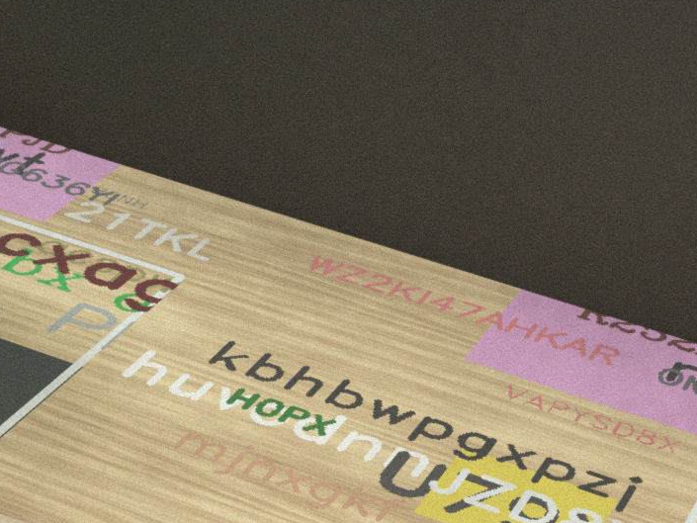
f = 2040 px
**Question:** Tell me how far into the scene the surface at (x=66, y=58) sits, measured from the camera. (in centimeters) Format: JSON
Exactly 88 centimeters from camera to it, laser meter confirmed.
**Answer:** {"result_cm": 88}

